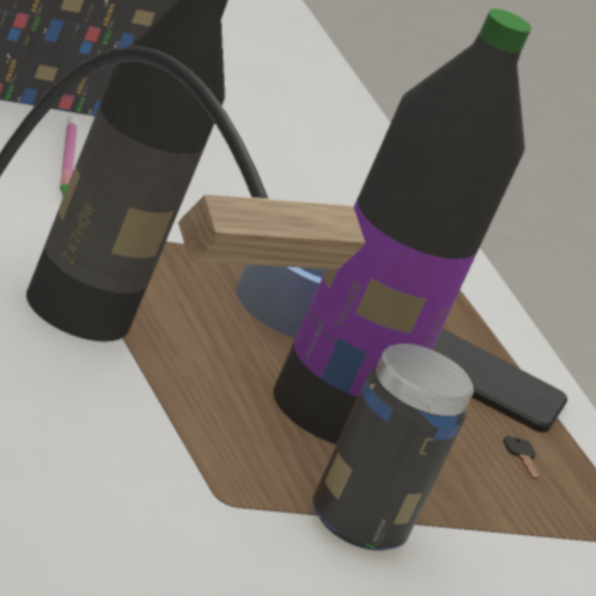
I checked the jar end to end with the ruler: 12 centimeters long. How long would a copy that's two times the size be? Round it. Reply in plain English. Going by the figure you gave, it's 24 centimeters.
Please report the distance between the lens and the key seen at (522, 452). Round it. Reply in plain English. Depth: 185 centimeters.
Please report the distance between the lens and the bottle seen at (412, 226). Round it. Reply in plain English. That's 171 centimeters.
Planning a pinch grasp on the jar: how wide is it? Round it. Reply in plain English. 6 centimeters wide.
